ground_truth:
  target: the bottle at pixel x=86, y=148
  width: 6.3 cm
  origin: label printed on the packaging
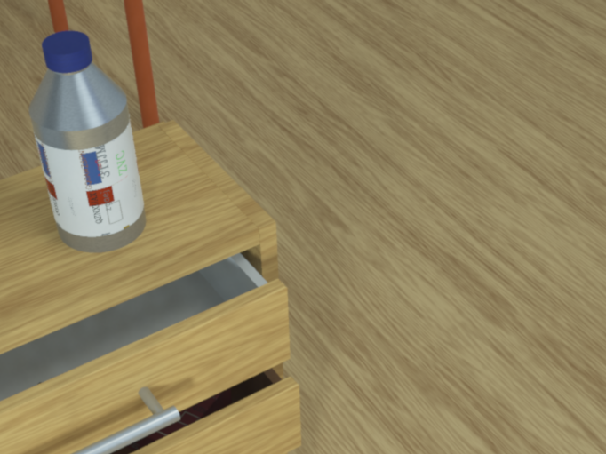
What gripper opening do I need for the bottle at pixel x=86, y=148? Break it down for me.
True size = 6.3 cm (from the question)
No estimate is needed, so the answer is 6.3 cm.
